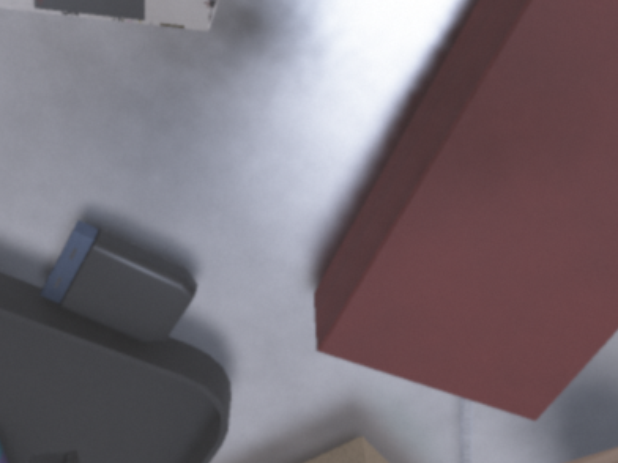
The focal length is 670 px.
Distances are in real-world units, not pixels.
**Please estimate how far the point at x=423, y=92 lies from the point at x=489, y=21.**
3.2 cm

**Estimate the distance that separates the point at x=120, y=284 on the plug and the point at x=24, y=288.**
3.8 cm

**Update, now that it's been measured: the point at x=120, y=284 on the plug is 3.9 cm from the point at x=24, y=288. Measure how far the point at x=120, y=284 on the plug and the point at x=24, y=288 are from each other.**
3.9 cm

